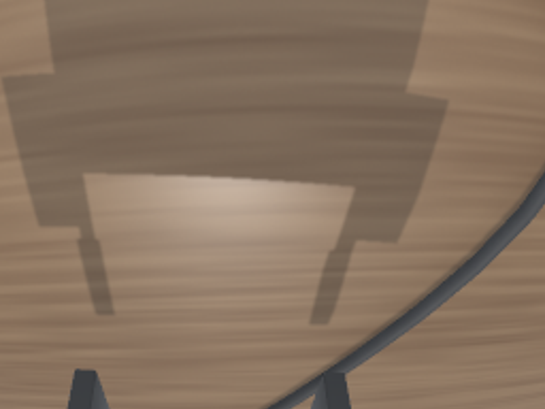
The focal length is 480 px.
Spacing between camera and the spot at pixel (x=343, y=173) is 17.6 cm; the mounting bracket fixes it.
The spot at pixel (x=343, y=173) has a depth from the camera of 17.6 cm.
